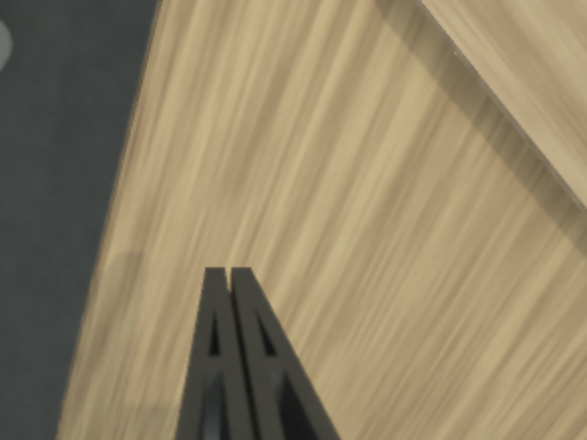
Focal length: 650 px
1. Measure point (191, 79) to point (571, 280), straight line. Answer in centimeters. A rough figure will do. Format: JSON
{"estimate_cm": 14}
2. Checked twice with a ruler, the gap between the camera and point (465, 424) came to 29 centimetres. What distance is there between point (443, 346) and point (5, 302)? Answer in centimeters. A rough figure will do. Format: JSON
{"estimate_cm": 122}
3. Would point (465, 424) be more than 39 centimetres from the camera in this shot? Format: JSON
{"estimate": false}
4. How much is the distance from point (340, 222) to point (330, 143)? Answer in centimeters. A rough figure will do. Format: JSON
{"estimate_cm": 3}
